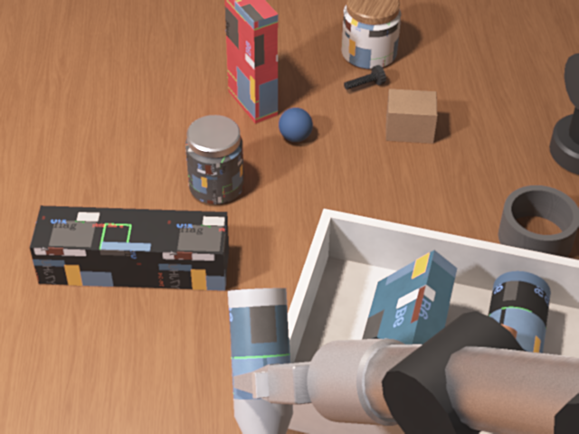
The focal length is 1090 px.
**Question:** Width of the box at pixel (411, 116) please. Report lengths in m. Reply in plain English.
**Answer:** For the box at pixel (411, 116), the width is 0.07 m.

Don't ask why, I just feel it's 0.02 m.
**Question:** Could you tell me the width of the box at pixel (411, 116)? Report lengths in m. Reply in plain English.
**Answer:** The box at pixel (411, 116) measures 0.07 m across.

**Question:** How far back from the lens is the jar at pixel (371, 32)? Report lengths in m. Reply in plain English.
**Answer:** The jar at pixel (371, 32) has a depth from the camera of 1.54 m.

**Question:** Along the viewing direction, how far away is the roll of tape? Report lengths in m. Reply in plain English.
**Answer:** The distance from the camera to the roll of tape is 1.39 m.

